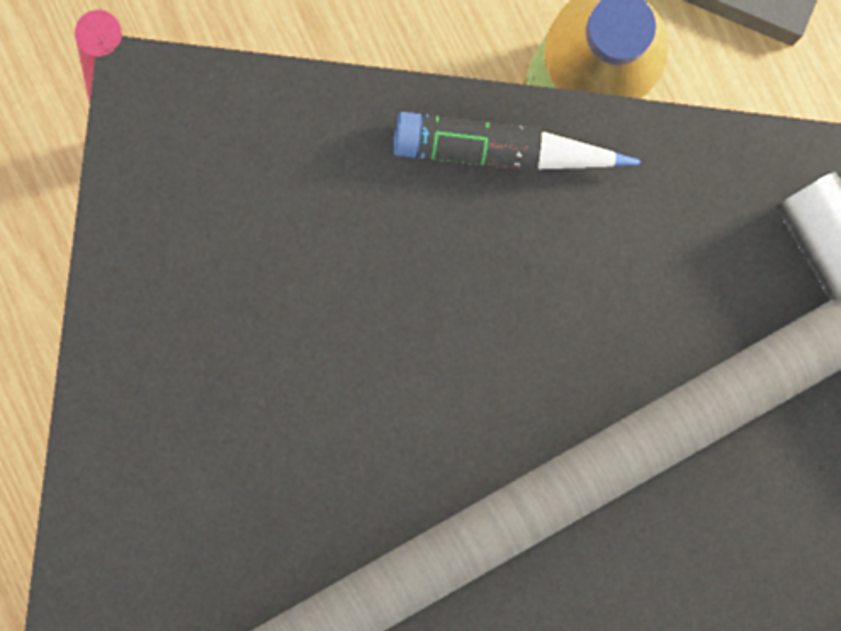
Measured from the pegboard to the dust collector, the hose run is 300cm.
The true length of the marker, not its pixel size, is 10cm.
